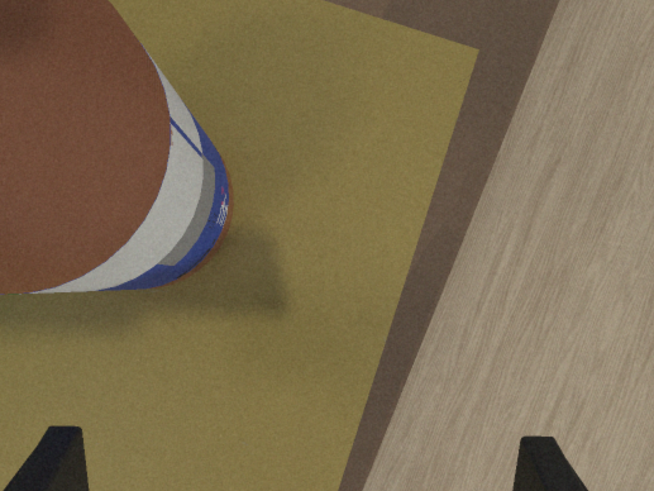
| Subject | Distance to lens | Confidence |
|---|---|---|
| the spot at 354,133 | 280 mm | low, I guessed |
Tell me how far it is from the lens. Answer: around 241 mm
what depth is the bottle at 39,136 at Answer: around 95 mm
